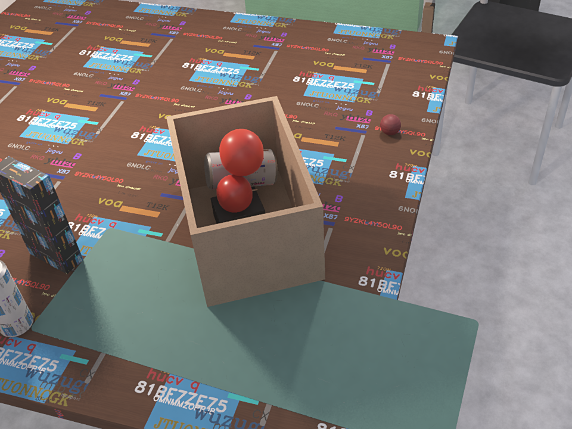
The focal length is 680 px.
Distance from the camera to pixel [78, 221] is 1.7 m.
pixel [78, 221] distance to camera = 1.7 m
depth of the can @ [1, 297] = 1.37 m
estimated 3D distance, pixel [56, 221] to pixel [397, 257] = 0.759 m
